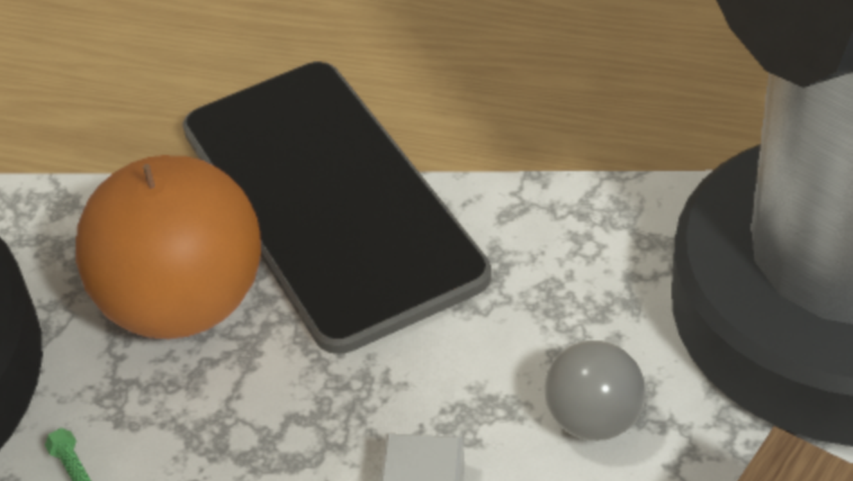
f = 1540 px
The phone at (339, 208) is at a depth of 61.5 cm.
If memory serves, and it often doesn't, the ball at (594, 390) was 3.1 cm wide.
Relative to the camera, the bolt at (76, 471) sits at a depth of 54.2 cm.
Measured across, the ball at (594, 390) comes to 3.3 cm.
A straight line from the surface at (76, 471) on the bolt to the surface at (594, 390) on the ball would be 18.2 cm long.
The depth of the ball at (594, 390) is 50.7 cm.
